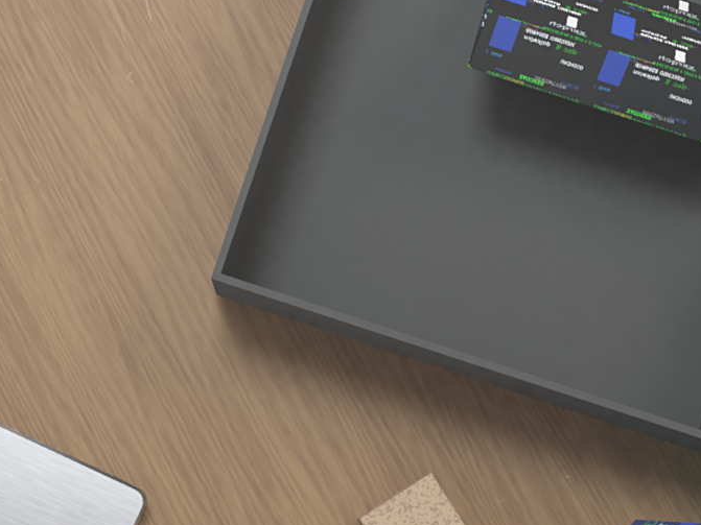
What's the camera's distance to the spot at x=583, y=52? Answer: About 926 millimeters
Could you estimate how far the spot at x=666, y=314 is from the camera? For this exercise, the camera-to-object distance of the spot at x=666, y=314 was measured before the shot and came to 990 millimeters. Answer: 990 millimeters
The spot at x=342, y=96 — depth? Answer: About 1001 millimeters
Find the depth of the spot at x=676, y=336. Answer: About 988 millimeters
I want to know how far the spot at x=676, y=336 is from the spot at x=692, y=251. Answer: About 52 millimeters
